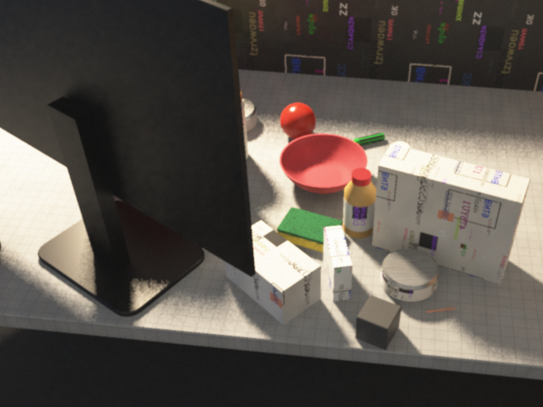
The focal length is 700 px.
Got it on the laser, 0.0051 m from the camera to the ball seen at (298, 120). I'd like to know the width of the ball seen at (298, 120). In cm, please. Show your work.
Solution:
0.0051 m can't be right, so I'll go by the picture.
Distance ≈ 128.8 cm
Opposite edges: (280, 121), (315, 121)
Size in the image = 315 - 280 = 35 px
Actual size = distance * size in the image / focal length = 128.8 * 35 / 700 = 6.4 cm
